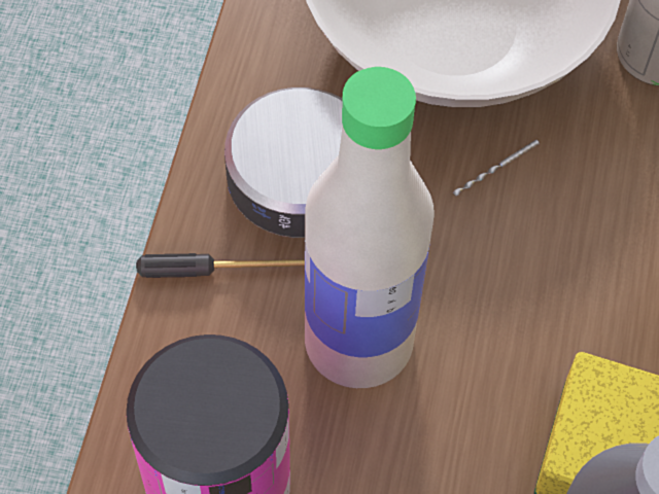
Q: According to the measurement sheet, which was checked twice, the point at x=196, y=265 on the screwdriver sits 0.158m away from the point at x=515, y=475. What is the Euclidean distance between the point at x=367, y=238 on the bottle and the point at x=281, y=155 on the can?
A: 0.132m
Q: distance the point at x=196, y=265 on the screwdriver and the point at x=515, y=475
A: 0.158m
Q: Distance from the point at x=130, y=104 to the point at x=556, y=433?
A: 1.037m
